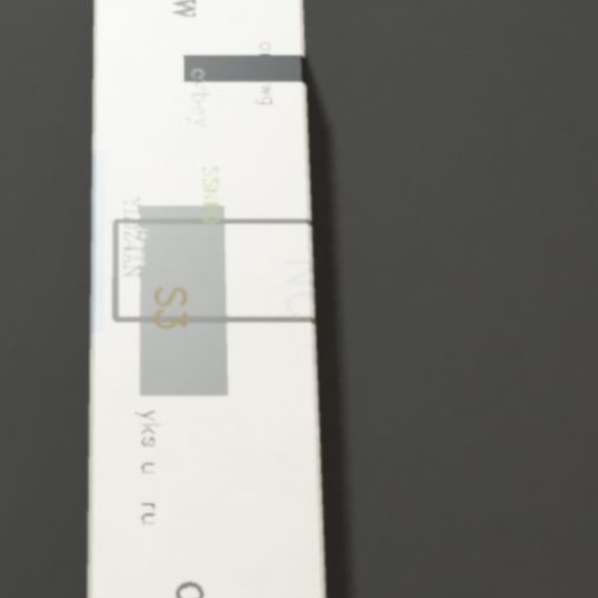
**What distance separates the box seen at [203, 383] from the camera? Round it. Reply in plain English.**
About 58 centimetres from the camera.

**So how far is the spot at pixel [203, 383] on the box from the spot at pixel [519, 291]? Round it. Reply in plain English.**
Looks like 9 centimetres.

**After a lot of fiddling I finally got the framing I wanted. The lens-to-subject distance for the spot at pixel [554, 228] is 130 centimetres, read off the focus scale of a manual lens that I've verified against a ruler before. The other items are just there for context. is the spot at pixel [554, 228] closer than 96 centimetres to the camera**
No

